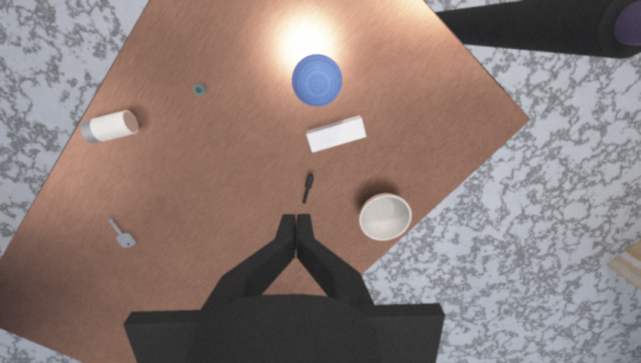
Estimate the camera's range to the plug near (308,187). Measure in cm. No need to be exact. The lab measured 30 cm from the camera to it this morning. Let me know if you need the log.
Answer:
30 cm
